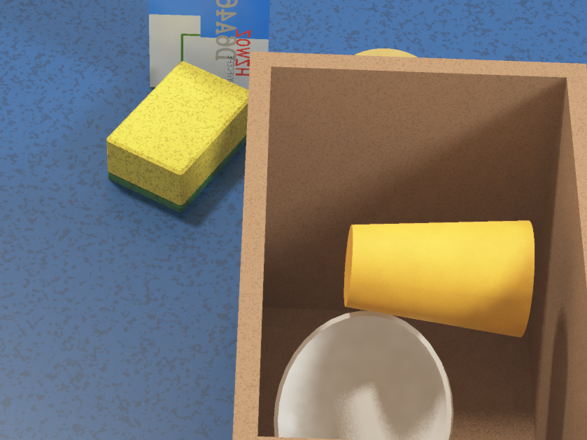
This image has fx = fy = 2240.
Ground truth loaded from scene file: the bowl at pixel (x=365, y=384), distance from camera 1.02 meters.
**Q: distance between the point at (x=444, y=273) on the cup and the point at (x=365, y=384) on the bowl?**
0.08 meters

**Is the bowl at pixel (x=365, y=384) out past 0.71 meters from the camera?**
yes

